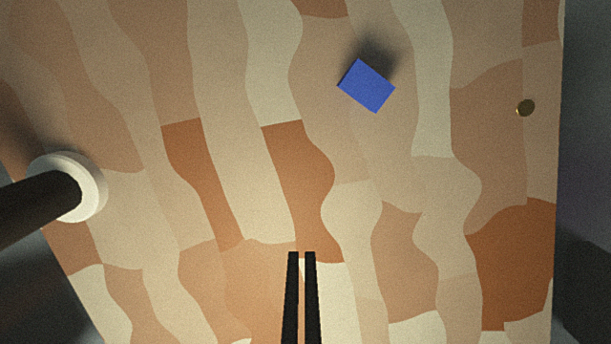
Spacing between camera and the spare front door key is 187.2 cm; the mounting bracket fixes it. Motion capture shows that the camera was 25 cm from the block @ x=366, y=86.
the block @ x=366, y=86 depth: 25 cm.
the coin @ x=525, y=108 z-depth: 28 cm.
